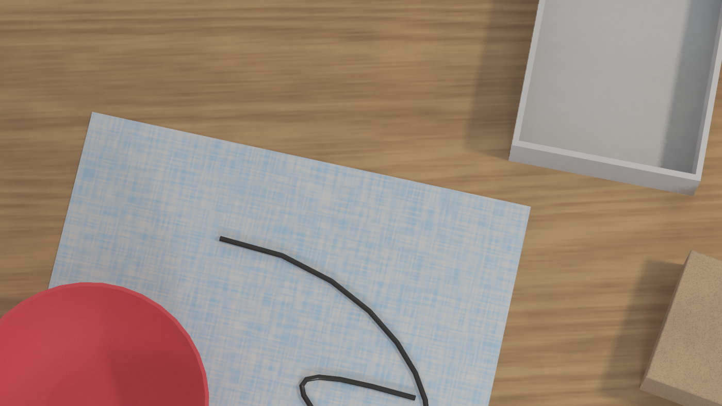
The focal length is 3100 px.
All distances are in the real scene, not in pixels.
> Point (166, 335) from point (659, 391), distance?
0.39m.
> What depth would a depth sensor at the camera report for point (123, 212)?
2.47m.
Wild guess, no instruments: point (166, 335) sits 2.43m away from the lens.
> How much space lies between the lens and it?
2.41m.
